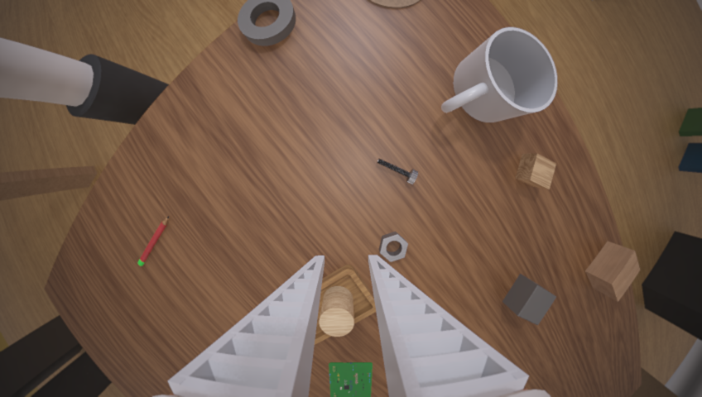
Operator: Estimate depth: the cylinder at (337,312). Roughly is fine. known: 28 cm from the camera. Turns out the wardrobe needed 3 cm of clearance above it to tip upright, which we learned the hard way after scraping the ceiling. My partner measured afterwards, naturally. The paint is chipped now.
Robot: 28 cm
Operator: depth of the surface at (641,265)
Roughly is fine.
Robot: Around 135 cm
